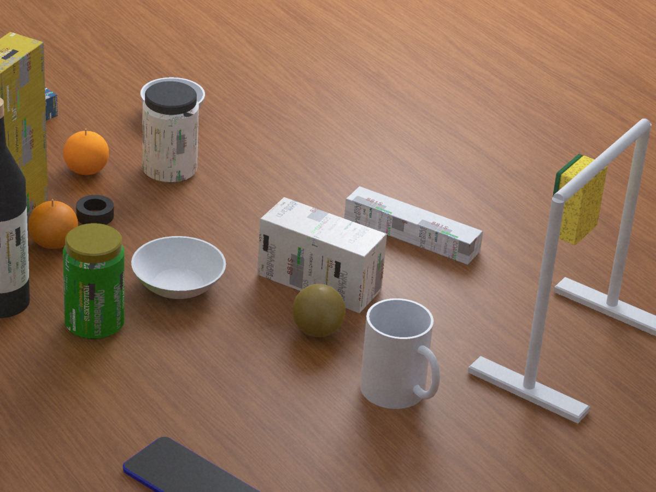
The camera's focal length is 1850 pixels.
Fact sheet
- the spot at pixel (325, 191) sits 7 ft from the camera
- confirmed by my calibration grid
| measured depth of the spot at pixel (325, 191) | 7 ft. |
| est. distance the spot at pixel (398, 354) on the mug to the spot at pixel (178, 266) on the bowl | 1 ft. |
